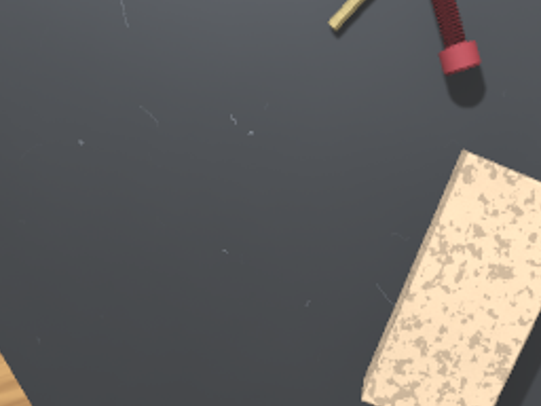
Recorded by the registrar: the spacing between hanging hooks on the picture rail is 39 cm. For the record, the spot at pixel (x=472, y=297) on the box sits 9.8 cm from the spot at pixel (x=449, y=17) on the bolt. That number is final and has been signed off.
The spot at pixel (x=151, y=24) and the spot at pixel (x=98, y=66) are 2.6 cm apart.
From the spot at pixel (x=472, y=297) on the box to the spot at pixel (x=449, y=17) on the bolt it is 9.8 cm.
